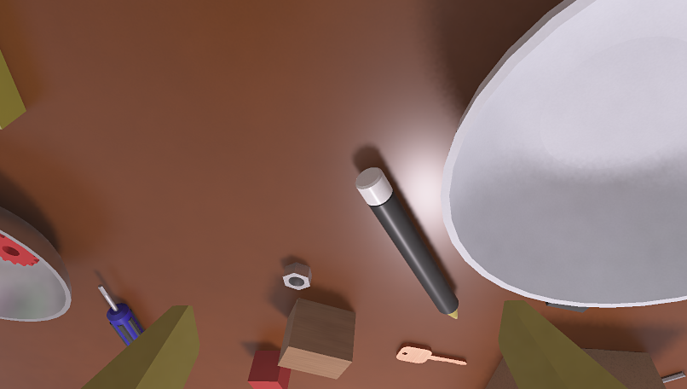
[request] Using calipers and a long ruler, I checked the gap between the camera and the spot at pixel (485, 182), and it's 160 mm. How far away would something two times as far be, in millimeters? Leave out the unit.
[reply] 320
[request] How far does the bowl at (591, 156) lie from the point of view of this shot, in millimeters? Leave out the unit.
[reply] 163
